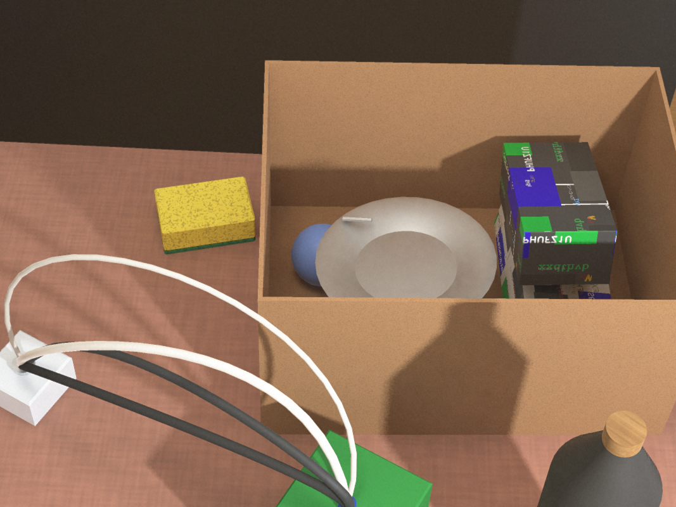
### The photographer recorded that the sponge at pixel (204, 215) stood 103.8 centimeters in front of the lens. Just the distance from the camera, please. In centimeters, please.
103.8 centimeters

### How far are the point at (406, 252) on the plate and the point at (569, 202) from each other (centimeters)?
12.8 centimeters

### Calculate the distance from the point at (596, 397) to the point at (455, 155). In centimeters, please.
23.4 centimeters

